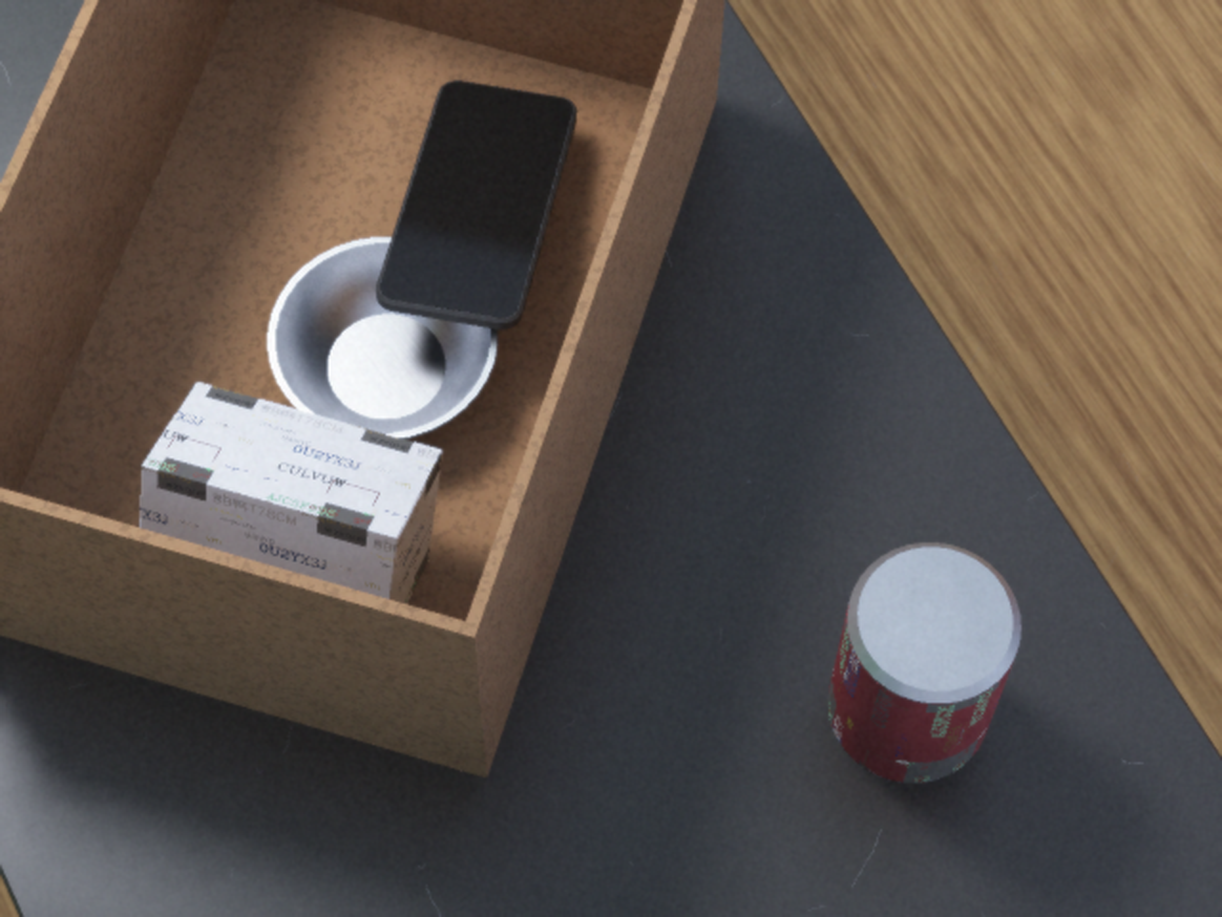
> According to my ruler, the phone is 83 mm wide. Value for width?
83 mm wide.
